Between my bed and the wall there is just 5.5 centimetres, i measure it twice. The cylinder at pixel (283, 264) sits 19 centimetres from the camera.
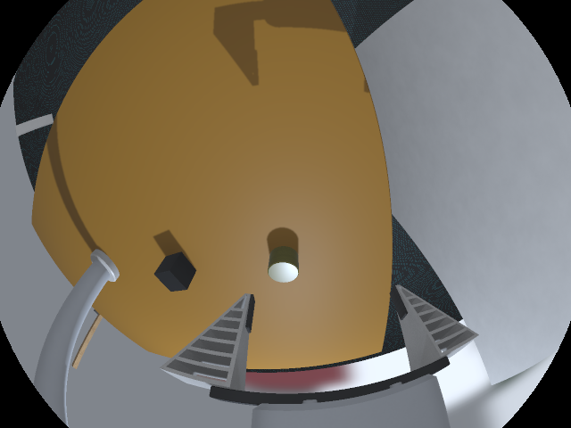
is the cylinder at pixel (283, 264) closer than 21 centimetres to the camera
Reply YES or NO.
YES.
